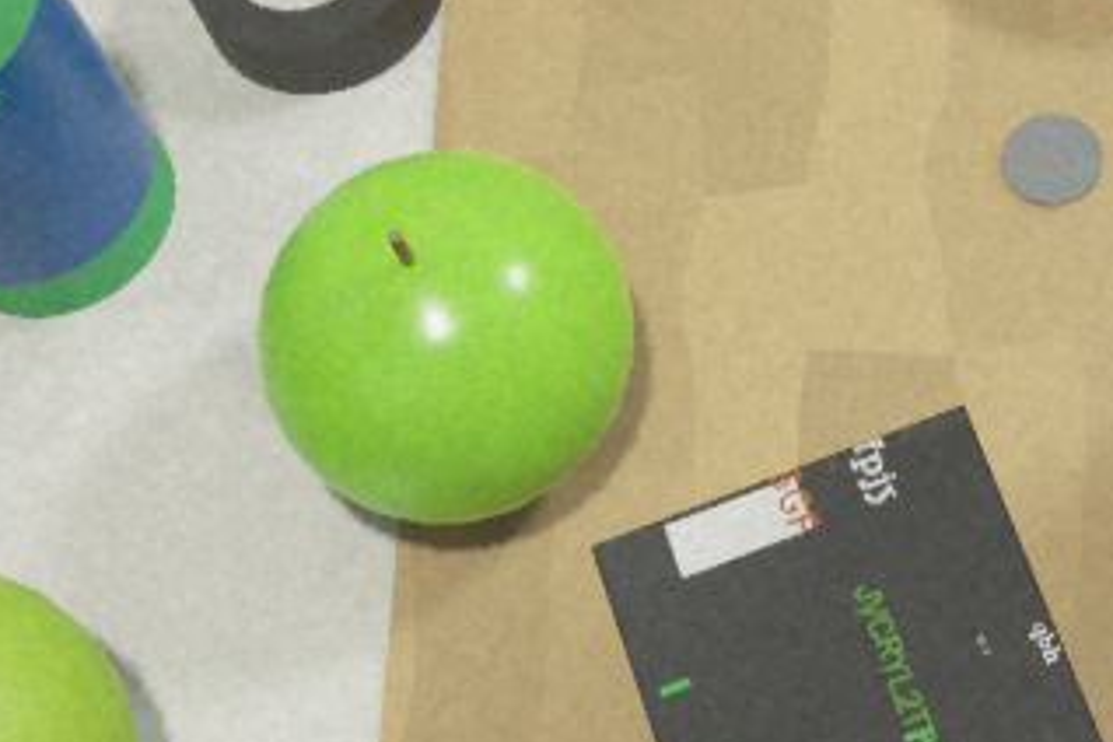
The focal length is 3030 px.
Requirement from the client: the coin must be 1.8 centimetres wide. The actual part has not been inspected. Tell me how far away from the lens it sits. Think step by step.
Actual size ≈ 1.9 cm
Edge pixels: (1002, 159), (1100, 159)
Size in the image = 1100 - 1002 = 98 px
Depth = focal length × actual size / size in the image = 3030 × 1.9 / 98 = 58.7 cm
